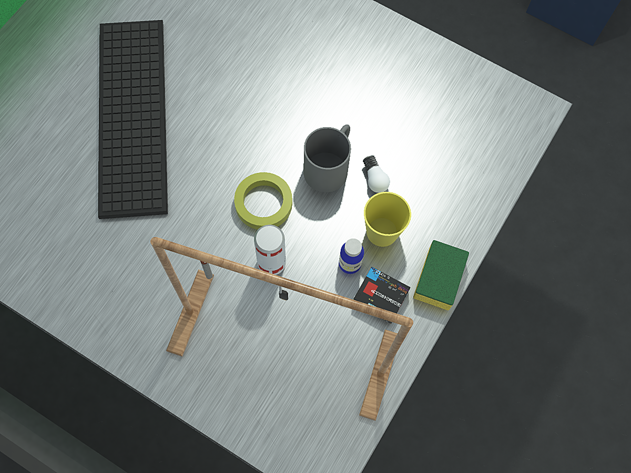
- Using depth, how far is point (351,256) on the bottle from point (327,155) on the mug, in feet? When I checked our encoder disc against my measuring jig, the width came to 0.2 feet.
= 0.8
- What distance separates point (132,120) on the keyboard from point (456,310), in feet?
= 3.7
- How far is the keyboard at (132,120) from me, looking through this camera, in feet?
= 5.1
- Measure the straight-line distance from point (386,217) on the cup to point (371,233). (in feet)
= 0.3
